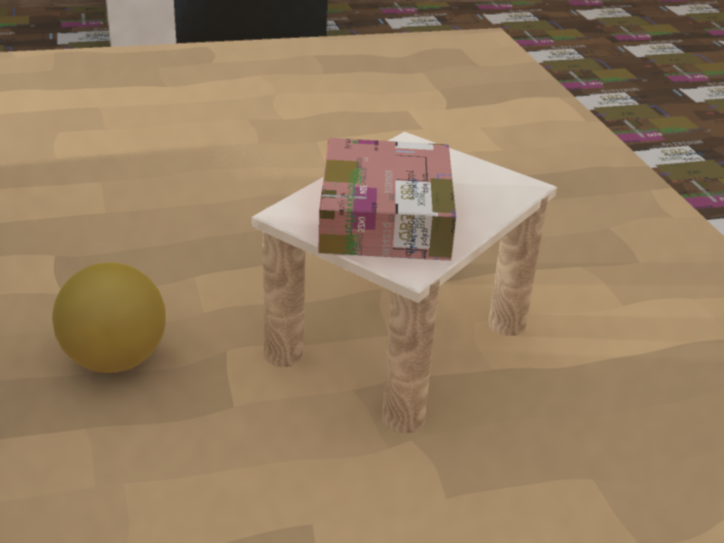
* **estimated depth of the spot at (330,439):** 0.56 metres
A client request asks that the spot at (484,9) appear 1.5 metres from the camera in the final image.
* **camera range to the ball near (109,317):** 0.56 metres
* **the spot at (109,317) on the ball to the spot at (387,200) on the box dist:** 0.17 metres
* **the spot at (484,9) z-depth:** 3.08 metres
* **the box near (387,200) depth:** 0.52 metres
